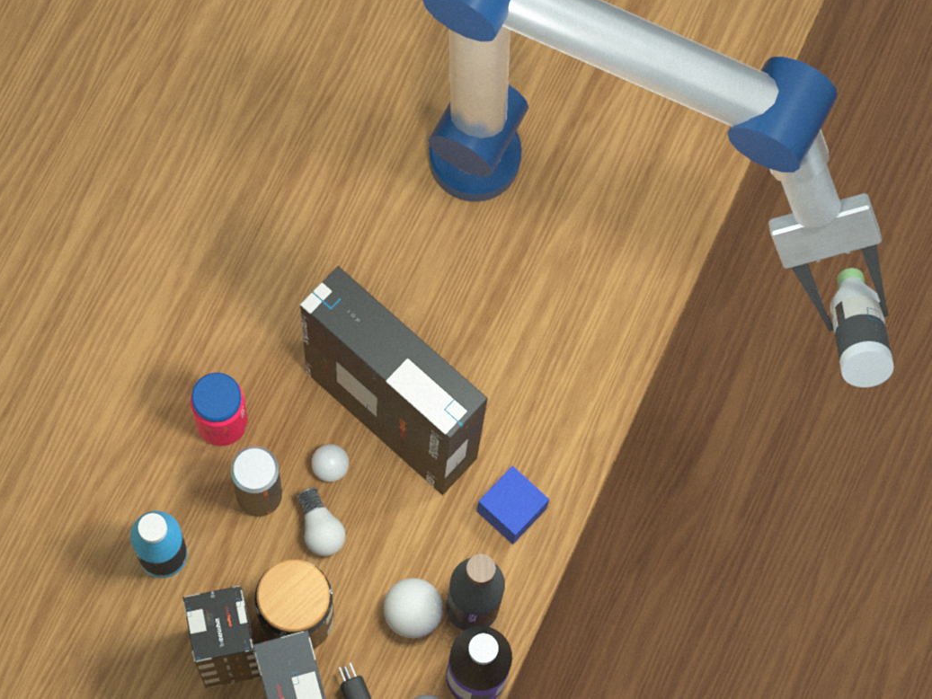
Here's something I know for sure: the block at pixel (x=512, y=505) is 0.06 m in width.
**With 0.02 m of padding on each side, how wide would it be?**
0.1 m

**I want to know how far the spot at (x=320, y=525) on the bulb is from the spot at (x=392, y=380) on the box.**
0.27 m

